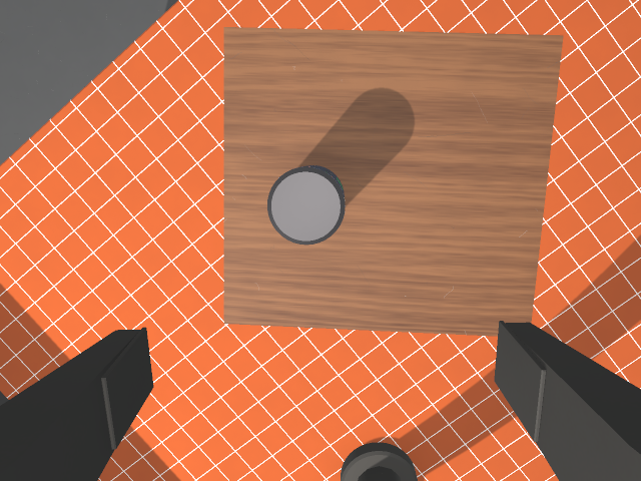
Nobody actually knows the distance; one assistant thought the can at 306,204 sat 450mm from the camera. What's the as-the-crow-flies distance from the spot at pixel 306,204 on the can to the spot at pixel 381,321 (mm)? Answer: Approx. 202mm
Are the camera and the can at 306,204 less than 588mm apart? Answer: Yes
